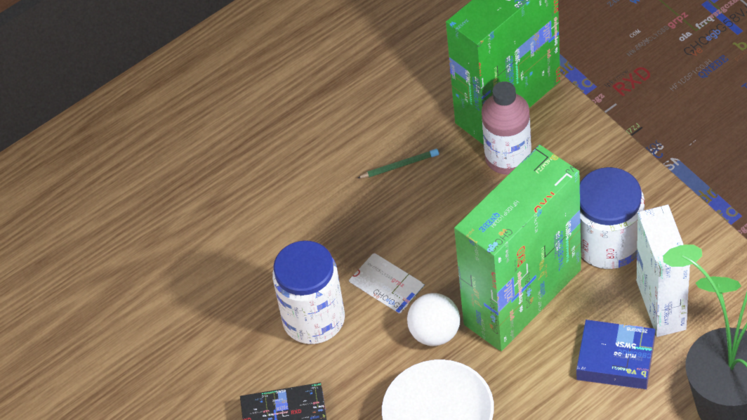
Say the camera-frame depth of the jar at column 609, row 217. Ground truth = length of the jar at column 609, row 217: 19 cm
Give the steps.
True span = 19.0 cm, as given
Edges: (611, 167), (613, 267)
Span in the image = sqrt((613 - 611)^2 + (267 - 167)^2) = 100 px
Focal length ≈ 2290 px
Depth = focal length * true span / span in the image = 2290 * 19.0 / 100 = 435.1 cm
